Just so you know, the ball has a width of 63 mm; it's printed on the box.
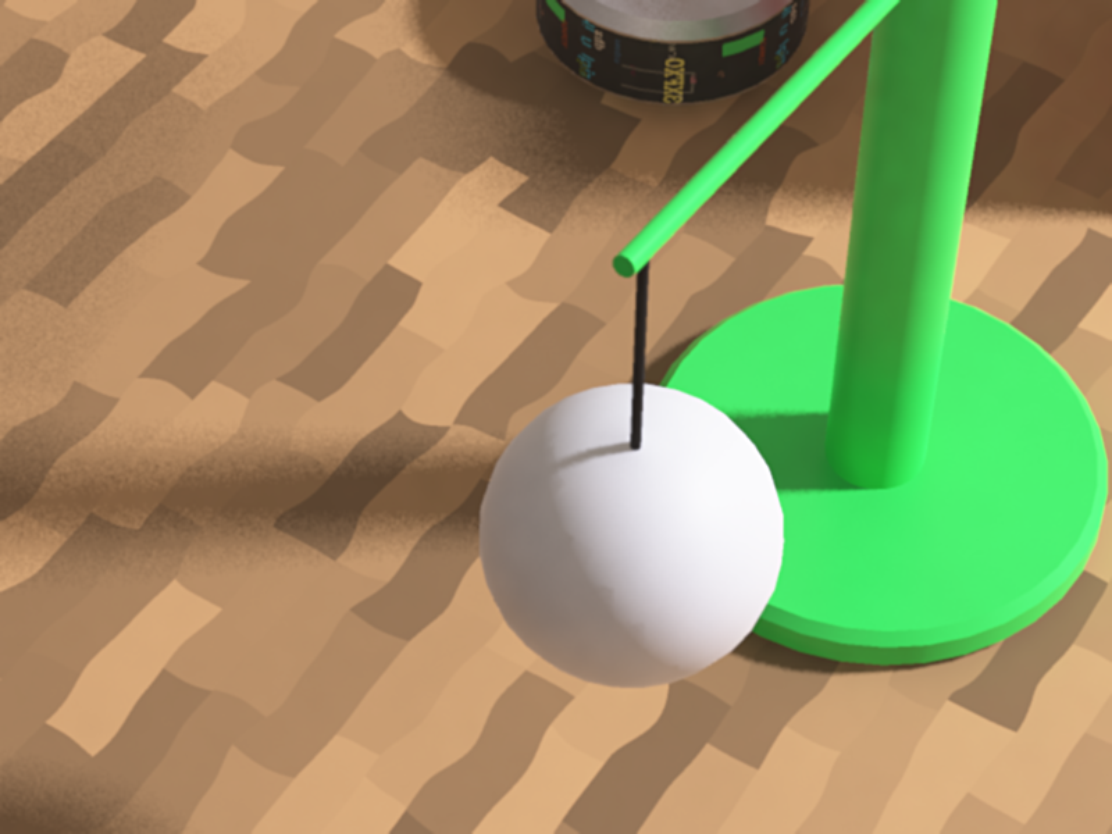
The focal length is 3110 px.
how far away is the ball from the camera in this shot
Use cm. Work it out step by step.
Real size ≈ 6.3 cm, as given
Edges: (480, 535), (781, 535)
Apparent size = 781 - 480 = 301 px
Depth = focal length × real size / apparent size = 3110 × 6.3 / 301 = 65.1 cm
